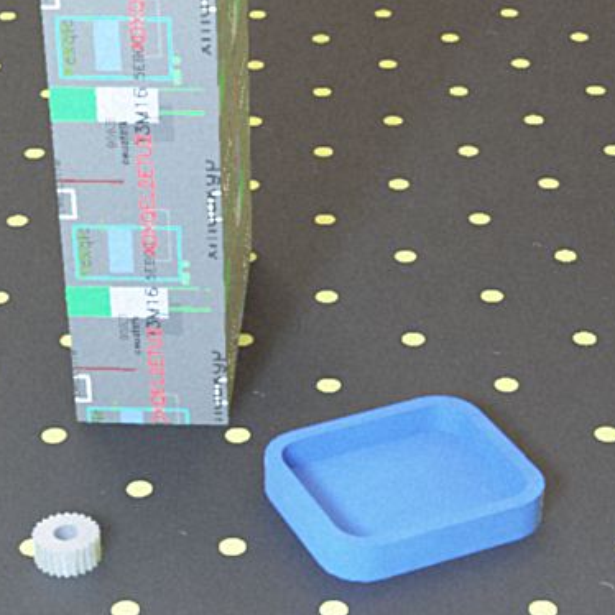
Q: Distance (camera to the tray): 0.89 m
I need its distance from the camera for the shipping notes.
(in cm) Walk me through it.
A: Depth ≈ 89.0 cm (given)
So the depth is 89.0 cm.
